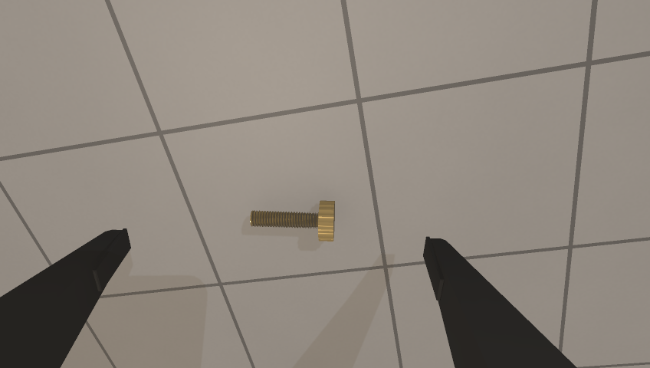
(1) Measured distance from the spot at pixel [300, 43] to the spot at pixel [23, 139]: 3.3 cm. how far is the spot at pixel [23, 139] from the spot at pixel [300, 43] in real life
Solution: 3.3 cm.
